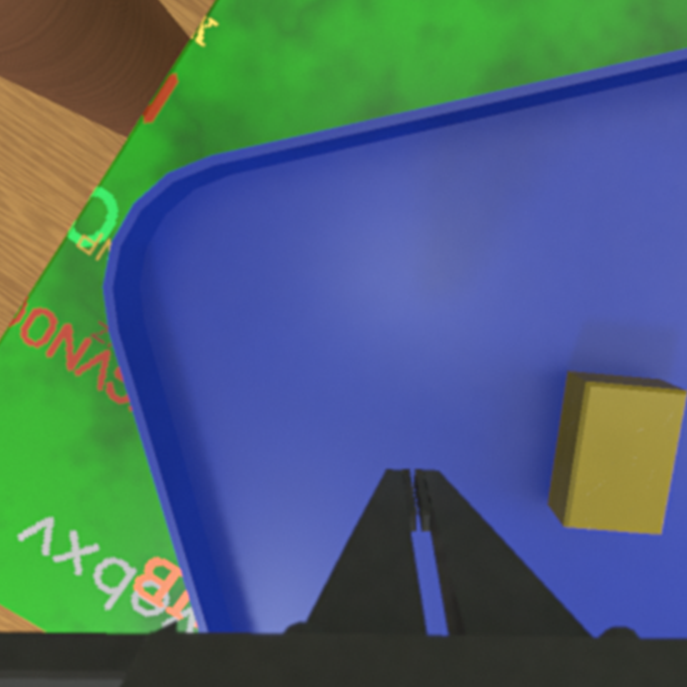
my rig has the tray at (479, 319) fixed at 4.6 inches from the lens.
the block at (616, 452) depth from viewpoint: 4.3 inches
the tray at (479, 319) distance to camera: 4.6 inches
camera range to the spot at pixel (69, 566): 5.4 inches
